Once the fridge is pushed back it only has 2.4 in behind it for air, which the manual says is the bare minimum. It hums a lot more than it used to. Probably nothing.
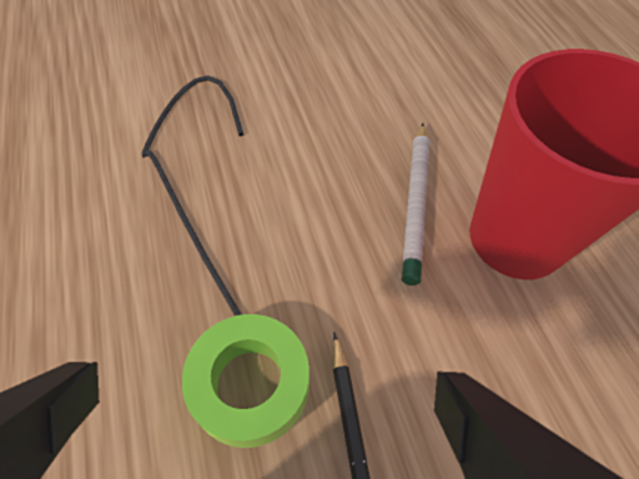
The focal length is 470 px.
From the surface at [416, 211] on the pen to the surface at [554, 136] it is 3 in.
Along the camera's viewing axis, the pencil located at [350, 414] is 9 in out.
